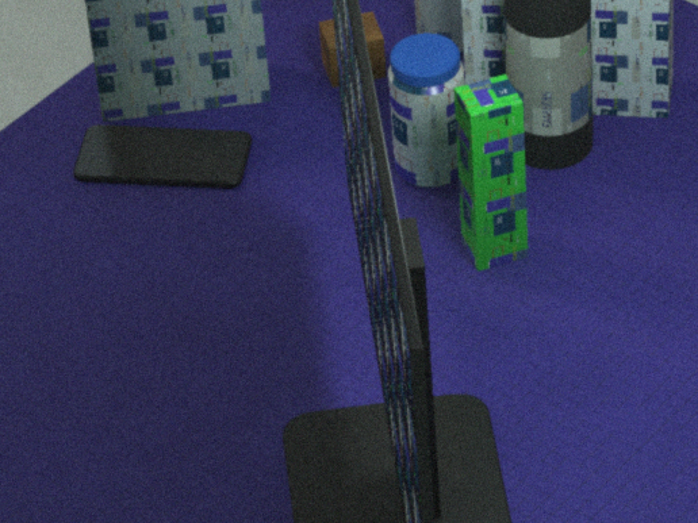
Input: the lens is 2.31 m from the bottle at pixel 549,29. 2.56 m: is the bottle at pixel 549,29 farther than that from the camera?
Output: no
